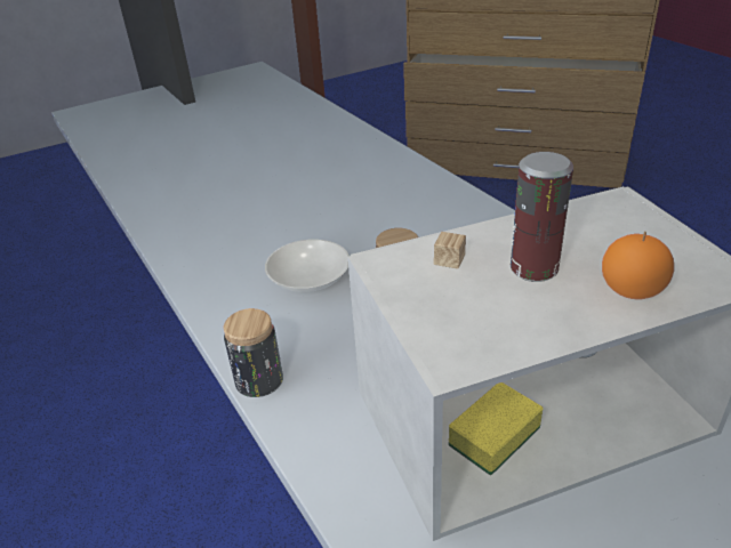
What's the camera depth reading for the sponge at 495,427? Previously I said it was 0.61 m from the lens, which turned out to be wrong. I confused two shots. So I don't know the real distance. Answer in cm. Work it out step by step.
Real size ≈ 10.8 cm
Opposite edges: (464, 456), (524, 396)
Apparent size = √((524 − 464)² + (456 − 396)²) = 85 px
Focal length ≈ 660 px
Depth = focal length × real size ÷ apparent size = 660 × 10.8 ÷ 85 = 83.9 cm
